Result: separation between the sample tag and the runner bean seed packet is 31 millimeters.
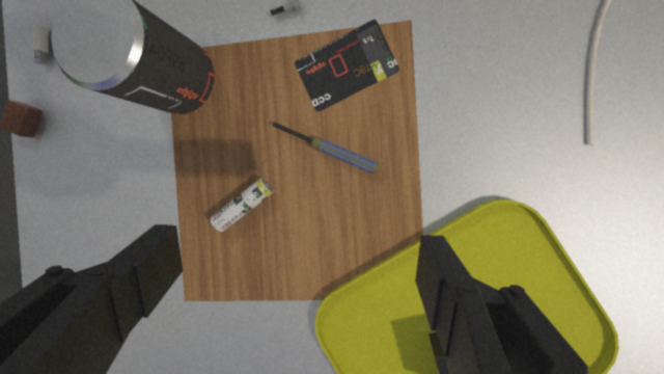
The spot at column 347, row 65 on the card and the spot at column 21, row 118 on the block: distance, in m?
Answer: About 0.344 meters.
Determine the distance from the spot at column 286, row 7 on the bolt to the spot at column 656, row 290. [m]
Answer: About 0.407 meters.
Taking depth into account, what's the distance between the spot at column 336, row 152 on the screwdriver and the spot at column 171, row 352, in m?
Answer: About 0.272 meters.
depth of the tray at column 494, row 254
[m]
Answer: About 0.309 meters.
